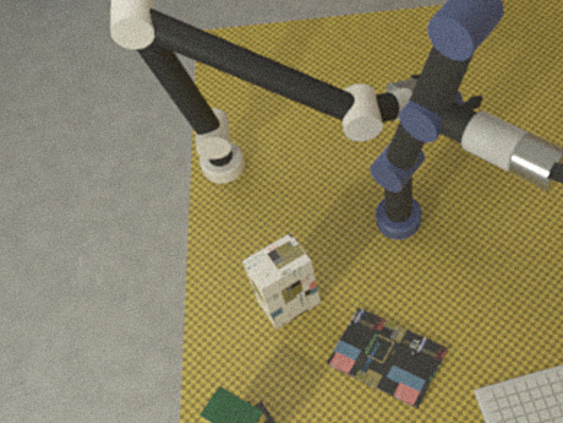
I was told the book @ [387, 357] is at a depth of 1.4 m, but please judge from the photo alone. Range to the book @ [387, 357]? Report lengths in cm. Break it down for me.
Real span ≈ 12.0 cm
Opposite edges: (372, 387), (401, 327)
Span in pixels = √((401 − 372)² + (387 − 327)²) = 67 px
Focal length ≈ 770 px
Distance = focal length × real span ÷ span in pixels = 770 × 12.0 ÷ 67 = 137.9 cm
